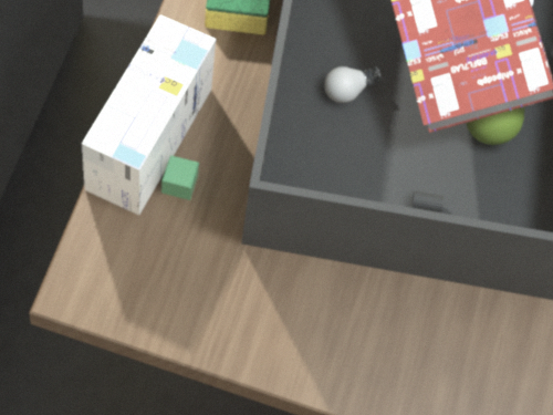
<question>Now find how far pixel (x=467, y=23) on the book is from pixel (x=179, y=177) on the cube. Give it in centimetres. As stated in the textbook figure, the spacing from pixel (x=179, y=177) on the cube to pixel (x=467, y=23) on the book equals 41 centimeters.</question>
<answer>41 centimeters</answer>
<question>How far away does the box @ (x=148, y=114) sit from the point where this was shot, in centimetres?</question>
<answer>189 centimeters</answer>
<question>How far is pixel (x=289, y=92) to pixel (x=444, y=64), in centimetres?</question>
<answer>23 centimeters</answer>
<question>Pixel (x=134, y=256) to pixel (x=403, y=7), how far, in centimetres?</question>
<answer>47 centimeters</answer>
